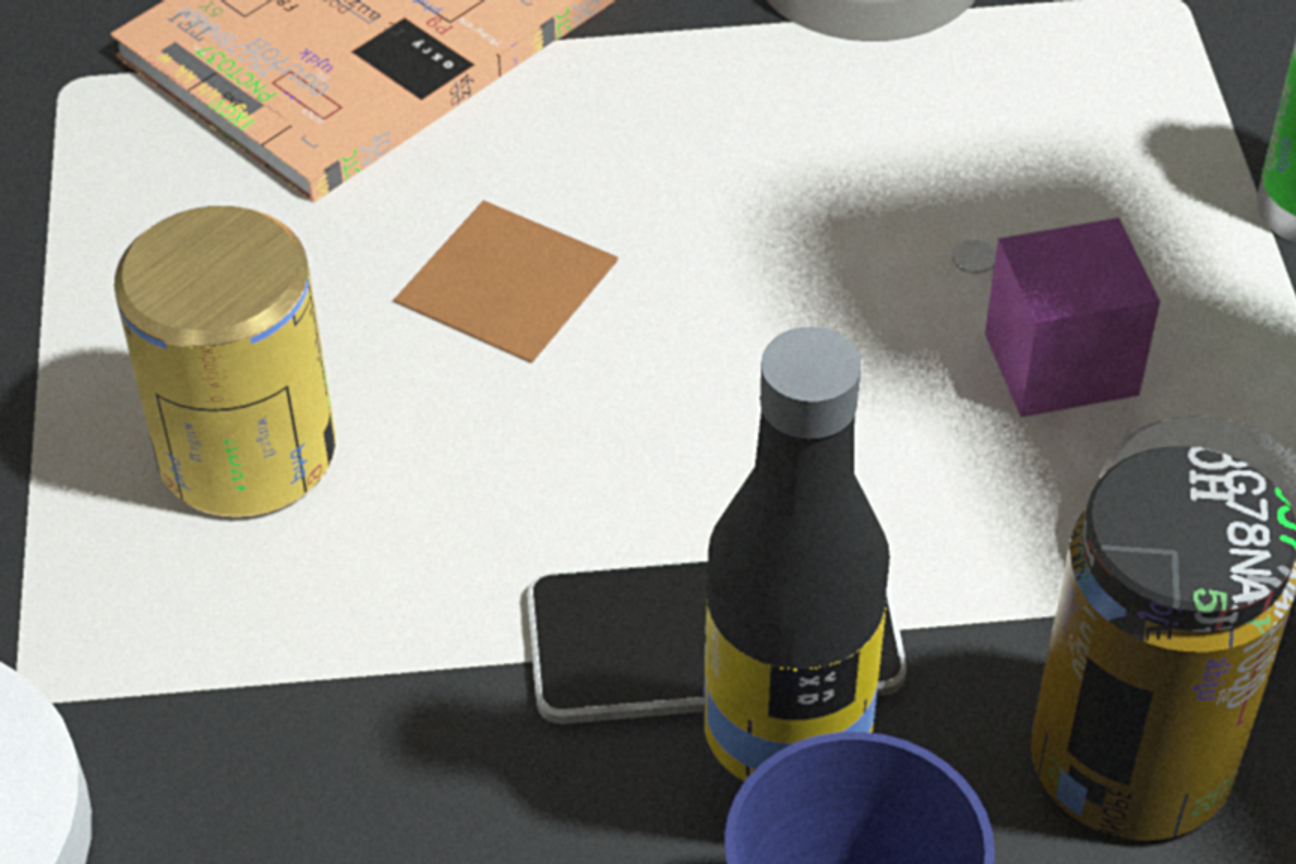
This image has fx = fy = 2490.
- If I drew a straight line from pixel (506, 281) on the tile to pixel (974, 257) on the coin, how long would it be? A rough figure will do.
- 20 cm.
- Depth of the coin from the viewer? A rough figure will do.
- 109 cm.
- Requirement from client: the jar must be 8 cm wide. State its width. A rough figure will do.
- 7 cm.
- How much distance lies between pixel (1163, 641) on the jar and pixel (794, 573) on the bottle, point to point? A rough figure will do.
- 13 cm.
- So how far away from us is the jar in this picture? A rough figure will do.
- 81 cm.
